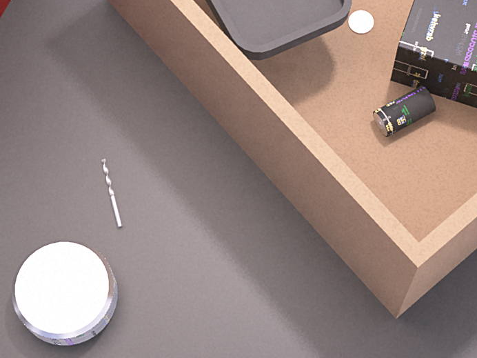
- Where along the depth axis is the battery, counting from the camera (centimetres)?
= 109.1
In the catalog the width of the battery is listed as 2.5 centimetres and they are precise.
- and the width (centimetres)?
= 2.5
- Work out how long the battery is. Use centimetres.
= 5.5
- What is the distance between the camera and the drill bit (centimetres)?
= 109.3
